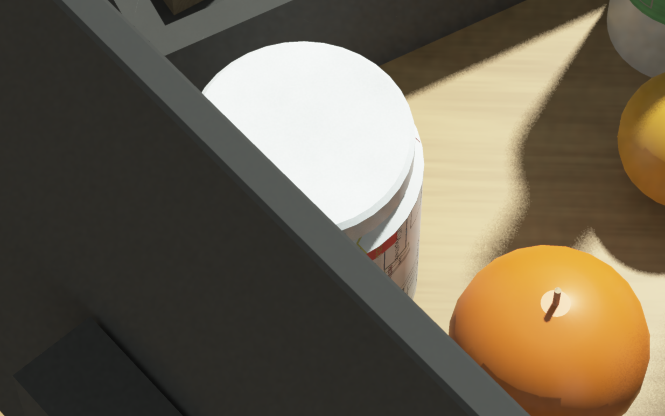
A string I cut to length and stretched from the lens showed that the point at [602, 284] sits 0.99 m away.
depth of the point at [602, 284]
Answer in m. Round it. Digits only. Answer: 0.99
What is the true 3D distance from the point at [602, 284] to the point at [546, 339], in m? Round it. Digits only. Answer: 0.04
